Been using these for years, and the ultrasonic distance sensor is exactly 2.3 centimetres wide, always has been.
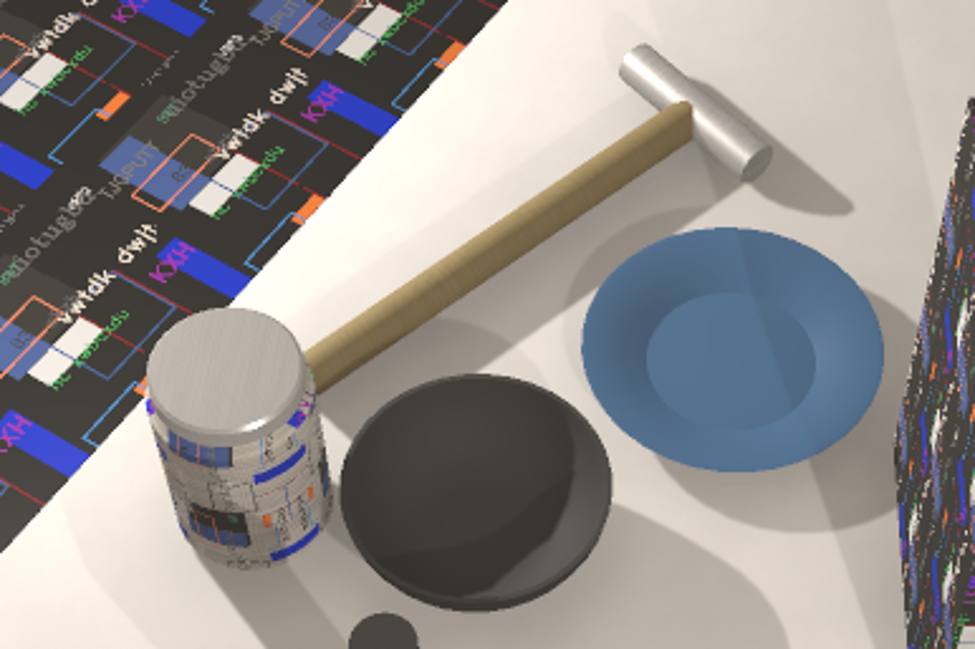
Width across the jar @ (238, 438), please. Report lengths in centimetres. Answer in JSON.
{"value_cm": 8.1}

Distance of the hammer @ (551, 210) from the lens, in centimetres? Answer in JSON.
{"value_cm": 133.9}

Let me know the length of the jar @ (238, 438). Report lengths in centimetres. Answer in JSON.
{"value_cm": 14.6}

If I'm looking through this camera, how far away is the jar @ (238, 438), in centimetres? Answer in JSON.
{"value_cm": 113.2}

